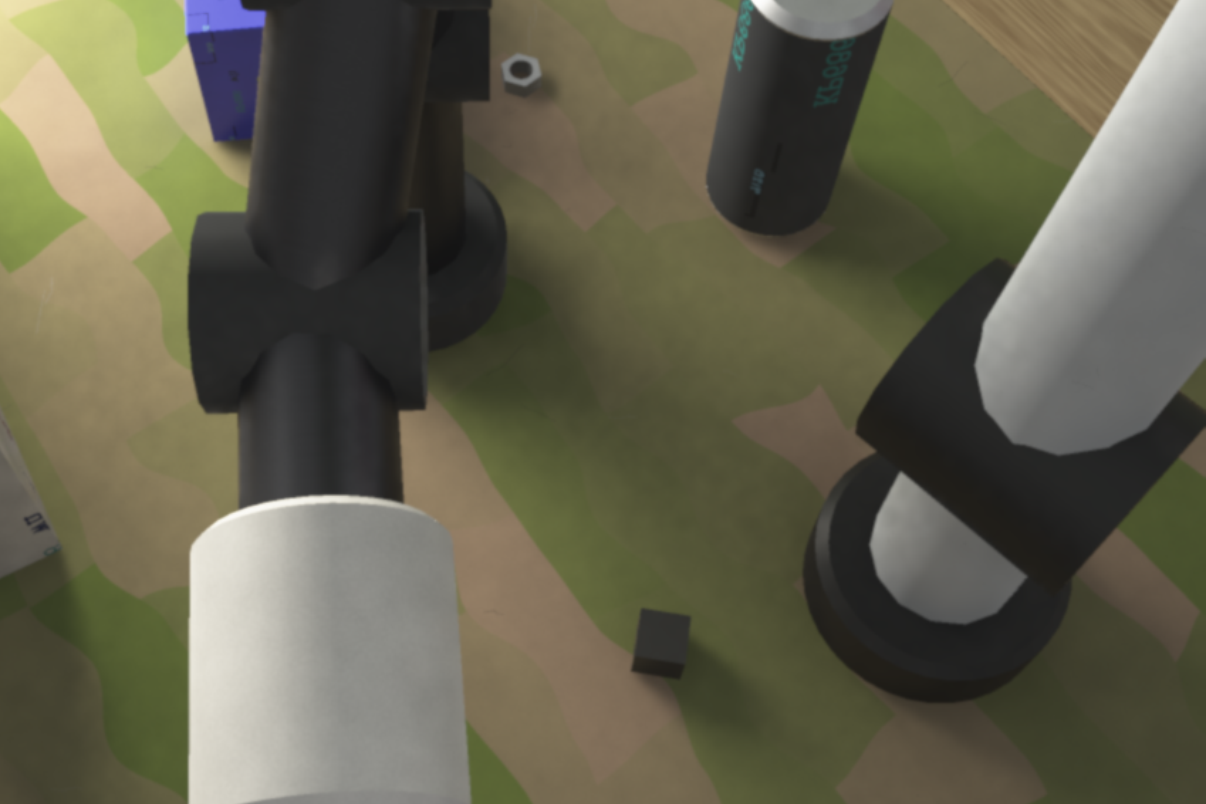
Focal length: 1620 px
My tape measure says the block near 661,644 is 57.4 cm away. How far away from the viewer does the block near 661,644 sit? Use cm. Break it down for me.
Depth = 57.4 cm (your figure)
No estimate is needed, so the answer is 57.4 cm.
